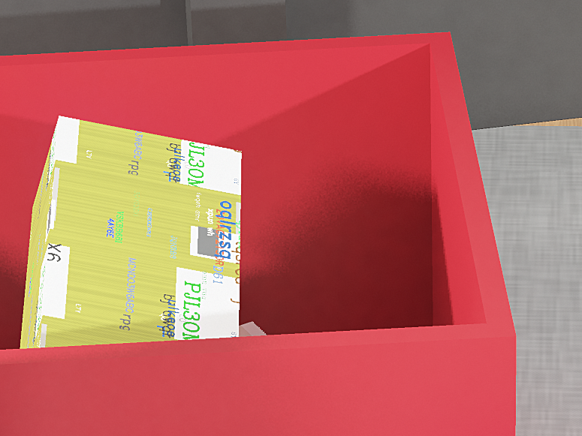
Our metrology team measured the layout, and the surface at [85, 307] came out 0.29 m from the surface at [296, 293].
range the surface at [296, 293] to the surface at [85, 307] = 0.29 m
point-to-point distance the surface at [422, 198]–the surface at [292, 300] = 0.1 m
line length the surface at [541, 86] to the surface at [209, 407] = 0.55 m
